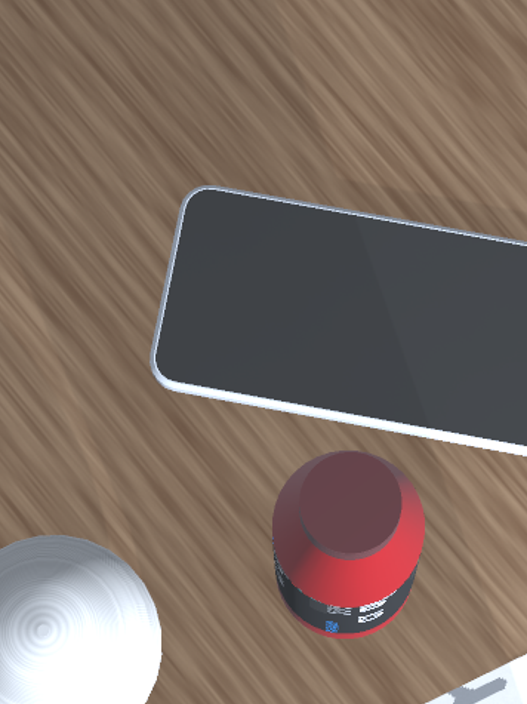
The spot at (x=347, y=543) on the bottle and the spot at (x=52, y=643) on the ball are 11.5cm apart.
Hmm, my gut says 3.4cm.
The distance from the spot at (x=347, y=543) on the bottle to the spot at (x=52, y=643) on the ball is 11.5cm.
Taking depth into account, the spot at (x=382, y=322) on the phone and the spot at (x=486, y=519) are 7.6cm apart.
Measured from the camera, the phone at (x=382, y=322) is 96cm away.
